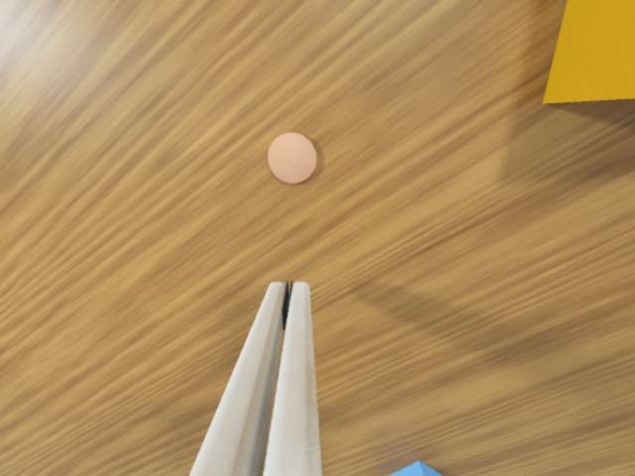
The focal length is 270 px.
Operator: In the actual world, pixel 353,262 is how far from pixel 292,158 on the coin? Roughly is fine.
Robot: About 2in
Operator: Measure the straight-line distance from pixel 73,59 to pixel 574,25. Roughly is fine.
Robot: About 6in
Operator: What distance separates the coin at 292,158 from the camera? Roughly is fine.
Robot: About 4in
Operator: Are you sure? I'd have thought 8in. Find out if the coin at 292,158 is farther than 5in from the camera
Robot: No
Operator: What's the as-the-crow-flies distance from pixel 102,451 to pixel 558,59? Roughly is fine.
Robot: About 12in
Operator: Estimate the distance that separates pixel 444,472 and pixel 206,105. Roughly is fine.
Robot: About 10in
